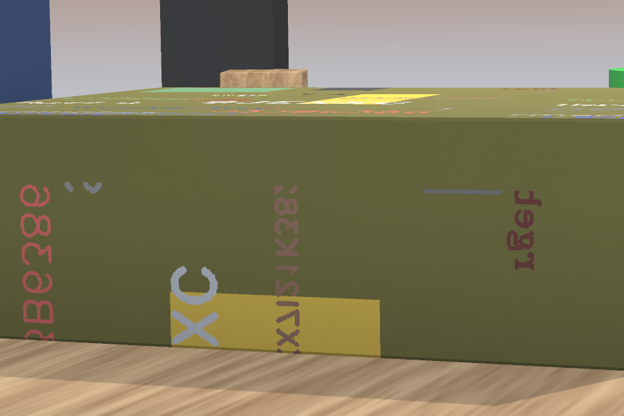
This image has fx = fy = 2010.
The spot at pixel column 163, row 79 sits 335.1 cm from the camera.
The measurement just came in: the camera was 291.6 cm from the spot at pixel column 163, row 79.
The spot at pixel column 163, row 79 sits 291.6 cm from the camera.
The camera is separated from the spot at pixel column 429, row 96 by 50.8 cm.
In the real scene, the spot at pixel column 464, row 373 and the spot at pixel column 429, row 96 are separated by 11.7 cm, point to point.
